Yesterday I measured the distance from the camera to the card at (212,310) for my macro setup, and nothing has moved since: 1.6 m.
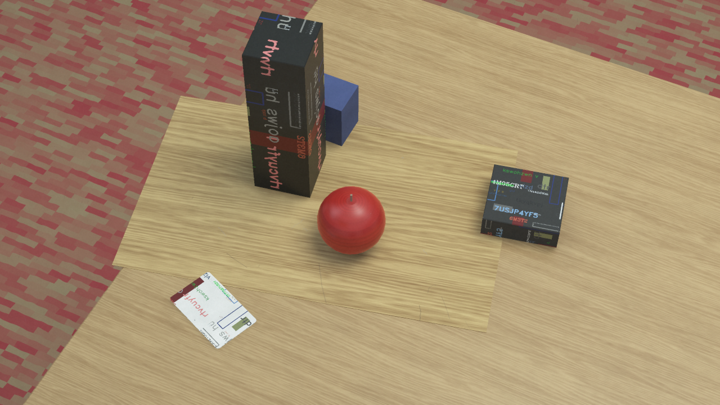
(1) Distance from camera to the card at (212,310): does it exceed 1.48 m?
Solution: Yes
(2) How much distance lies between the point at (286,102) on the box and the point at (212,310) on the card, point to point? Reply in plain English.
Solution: 0.28 m
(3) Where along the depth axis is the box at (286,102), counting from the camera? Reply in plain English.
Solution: The camera is 1.57 m from the box at (286,102).
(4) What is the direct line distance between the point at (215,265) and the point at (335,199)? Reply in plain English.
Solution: 0.18 m
